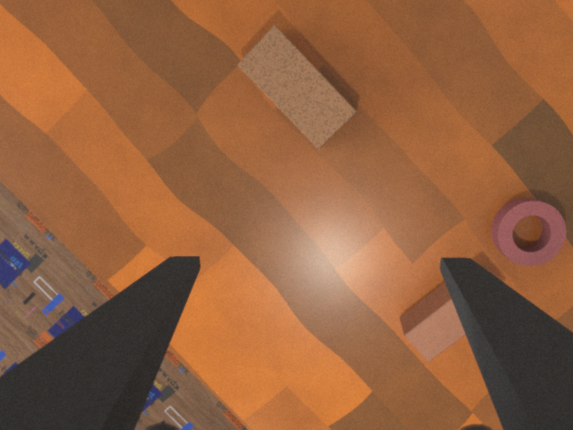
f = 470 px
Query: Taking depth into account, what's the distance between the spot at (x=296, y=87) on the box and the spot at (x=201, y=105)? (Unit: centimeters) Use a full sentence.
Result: The straight-line distance between the spot at (x=296, y=87) on the box and the spot at (x=201, y=105) is 9.3 centimeters.
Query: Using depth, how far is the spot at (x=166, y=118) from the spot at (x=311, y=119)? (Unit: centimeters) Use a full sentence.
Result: Going straight from the spot at (x=166, y=118) to the spot at (x=311, y=119) covers 13.4 centimeters.
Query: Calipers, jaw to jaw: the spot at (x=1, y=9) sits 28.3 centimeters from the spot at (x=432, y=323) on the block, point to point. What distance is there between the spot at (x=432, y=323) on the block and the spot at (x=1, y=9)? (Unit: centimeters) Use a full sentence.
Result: A string stretched from the spot at (x=432, y=323) on the block to the spot at (x=1, y=9) would measure 28.3 centimeters.
